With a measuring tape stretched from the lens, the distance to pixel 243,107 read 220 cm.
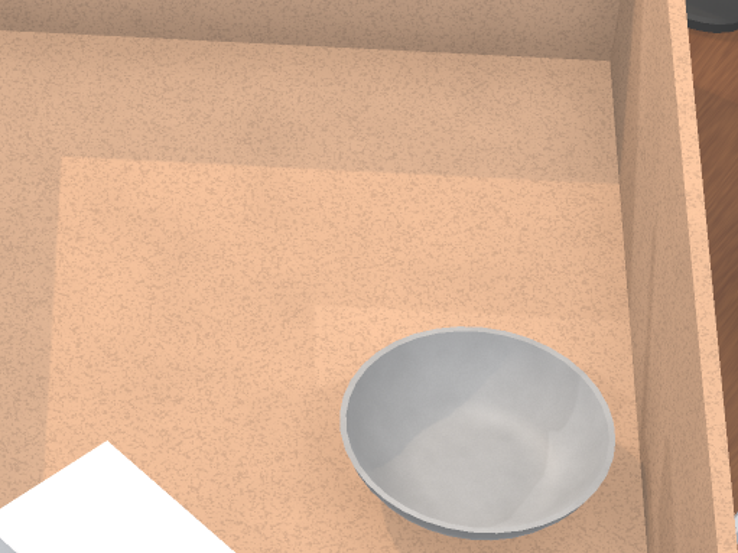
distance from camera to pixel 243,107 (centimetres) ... 220
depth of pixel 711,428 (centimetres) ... 185
